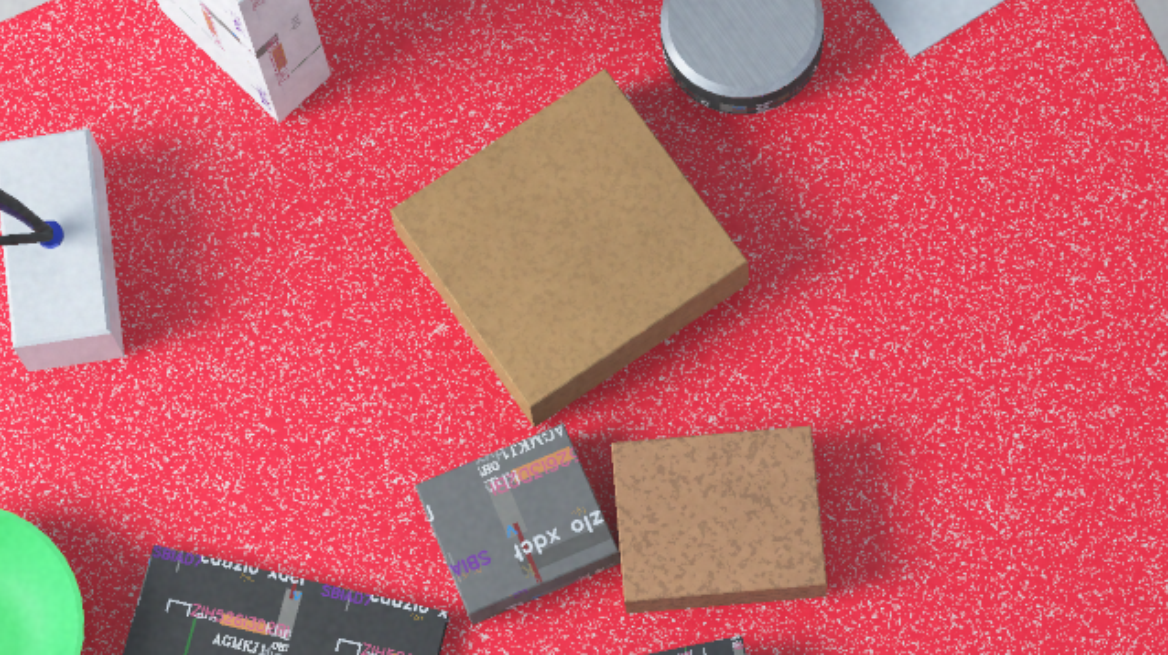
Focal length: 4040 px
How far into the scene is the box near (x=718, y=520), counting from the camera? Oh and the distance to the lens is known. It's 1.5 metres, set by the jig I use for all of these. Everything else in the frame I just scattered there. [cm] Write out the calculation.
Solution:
Distance from the camera ~ 150.0 cm (given)
So the depth is 150.0 cm.
